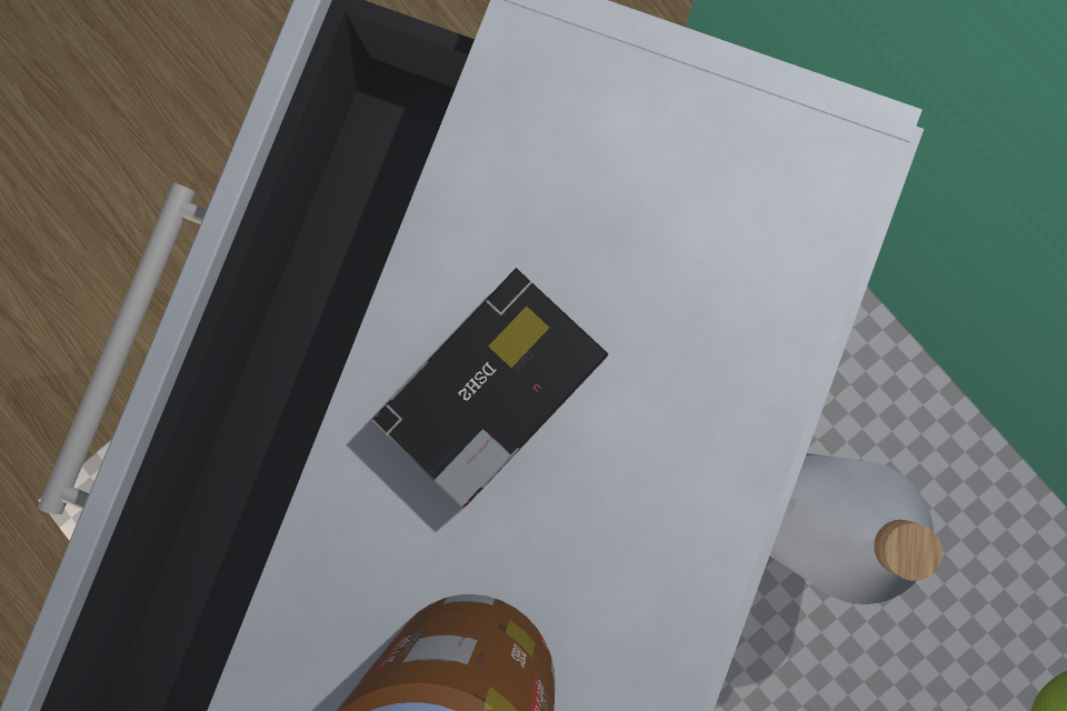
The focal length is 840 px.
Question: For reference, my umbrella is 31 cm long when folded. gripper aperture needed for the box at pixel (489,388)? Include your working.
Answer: Depth ~ 32.6 cm
Edge pixels: (443, 344), (536, 431)
Size in the image = sqrt((536 - 443)**2 + (431 - 344)**2) = 127 px
Actual size = depth * size in the image / focal length = 32.6 * 127 / 840 = 4.9 cm
